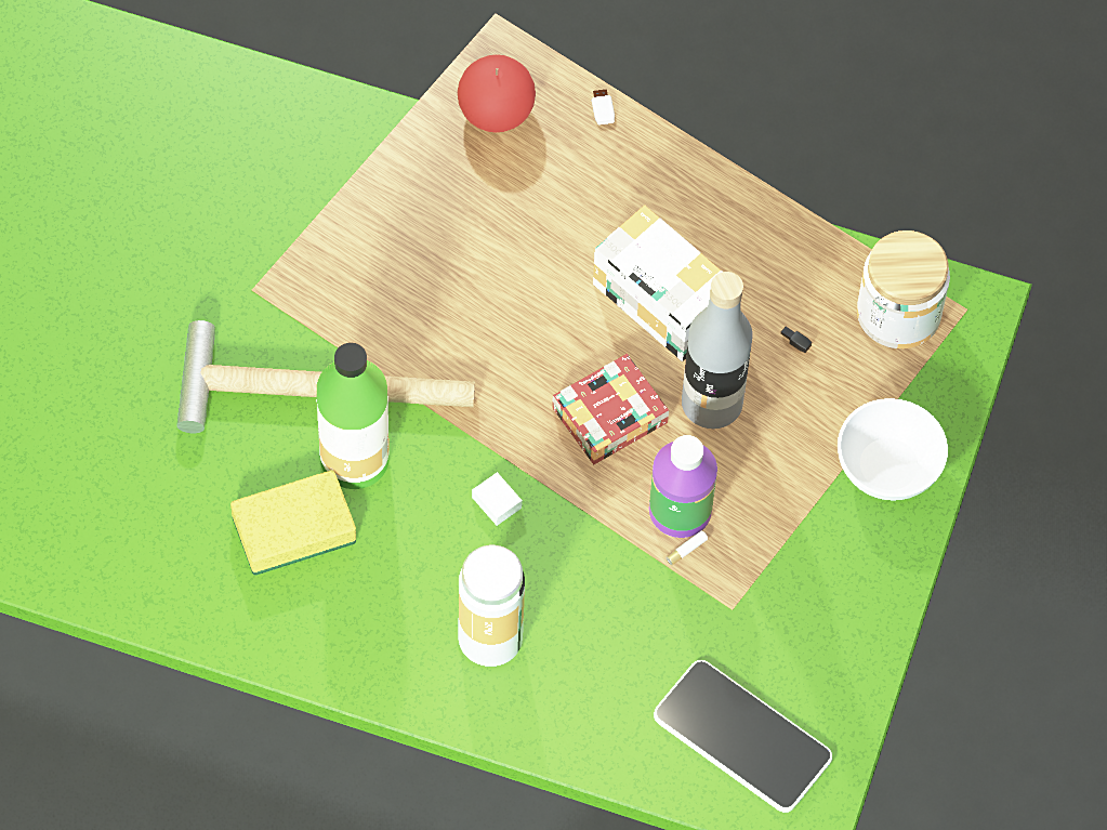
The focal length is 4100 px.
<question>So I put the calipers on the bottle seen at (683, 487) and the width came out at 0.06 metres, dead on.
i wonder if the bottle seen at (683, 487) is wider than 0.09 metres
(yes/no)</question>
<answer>no</answer>
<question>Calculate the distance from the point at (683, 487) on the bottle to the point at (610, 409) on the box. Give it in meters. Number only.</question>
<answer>0.15</answer>
